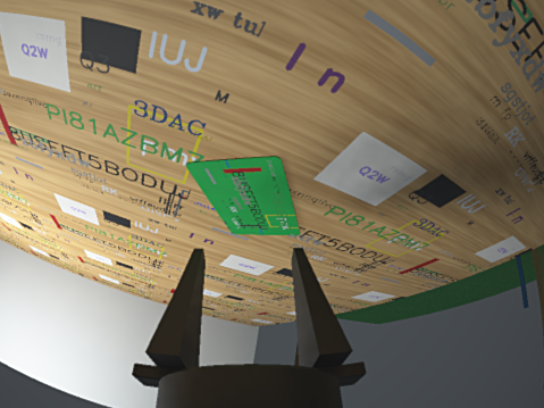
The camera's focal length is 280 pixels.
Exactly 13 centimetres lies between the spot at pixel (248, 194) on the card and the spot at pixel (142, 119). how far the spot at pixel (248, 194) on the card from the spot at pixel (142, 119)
13 centimetres
